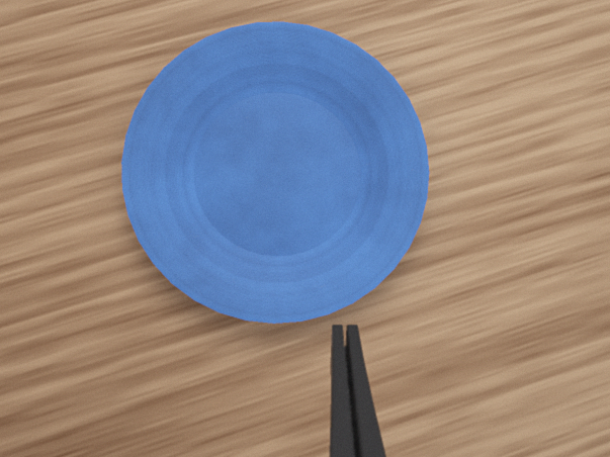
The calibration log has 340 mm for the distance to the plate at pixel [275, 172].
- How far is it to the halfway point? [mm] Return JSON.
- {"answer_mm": 170}
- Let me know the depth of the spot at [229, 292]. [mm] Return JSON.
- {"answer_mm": 317}
